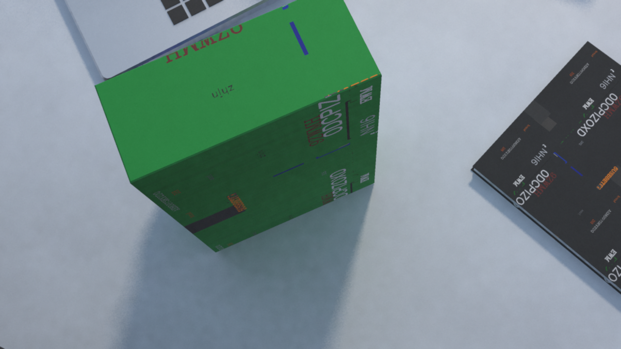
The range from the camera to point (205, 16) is 65.4 centimetres.
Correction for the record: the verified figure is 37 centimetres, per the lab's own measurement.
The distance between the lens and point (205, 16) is 37 centimetres.
